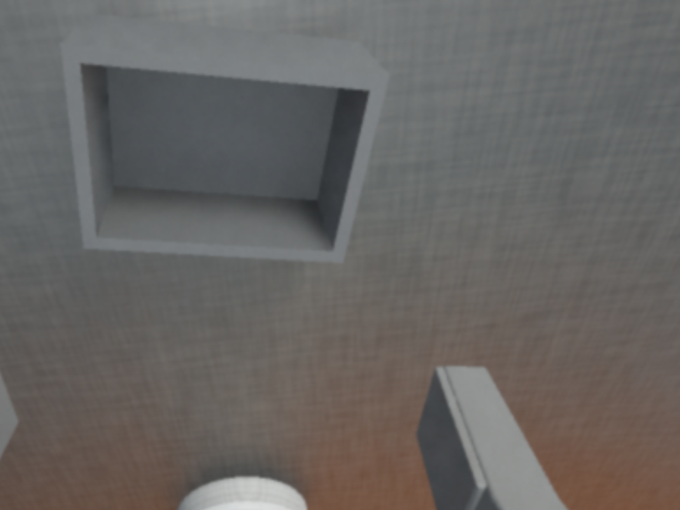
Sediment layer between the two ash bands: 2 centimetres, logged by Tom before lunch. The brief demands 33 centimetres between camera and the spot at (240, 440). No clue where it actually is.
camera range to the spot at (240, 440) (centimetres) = 30
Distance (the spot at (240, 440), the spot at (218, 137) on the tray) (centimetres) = 19
